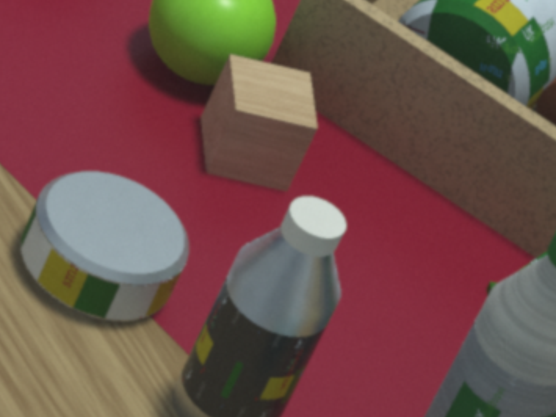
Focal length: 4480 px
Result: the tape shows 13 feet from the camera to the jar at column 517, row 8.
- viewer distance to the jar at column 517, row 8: 13 feet
